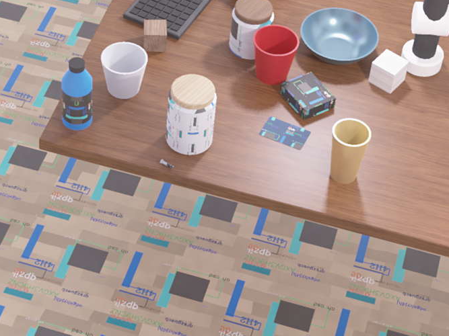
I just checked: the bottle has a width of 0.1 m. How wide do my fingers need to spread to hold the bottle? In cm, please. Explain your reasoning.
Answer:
True size = 10.0 cm (from the question)
There's nothing to calculate: the width is 10.0 cm.
